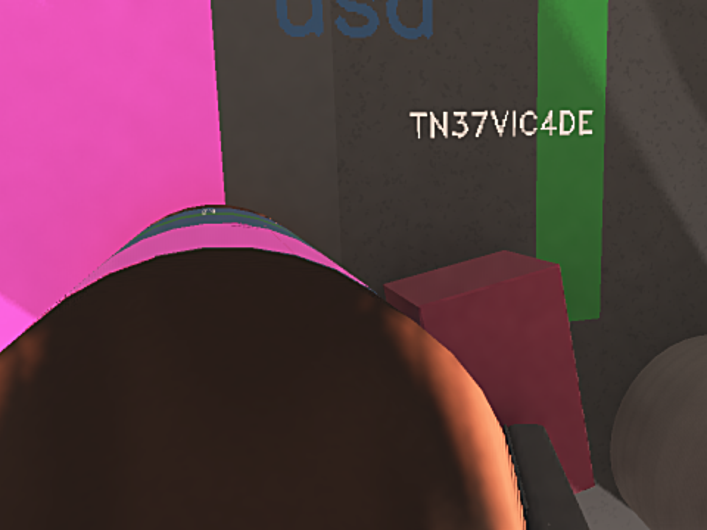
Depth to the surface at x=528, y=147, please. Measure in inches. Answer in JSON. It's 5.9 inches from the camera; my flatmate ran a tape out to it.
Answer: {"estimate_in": 5.9}
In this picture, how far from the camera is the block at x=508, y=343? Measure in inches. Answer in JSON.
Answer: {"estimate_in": 5}
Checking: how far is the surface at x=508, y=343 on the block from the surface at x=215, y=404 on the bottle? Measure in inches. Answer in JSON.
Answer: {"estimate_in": 4.1}
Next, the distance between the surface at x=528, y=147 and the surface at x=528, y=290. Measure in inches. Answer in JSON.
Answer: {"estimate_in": 1.7}
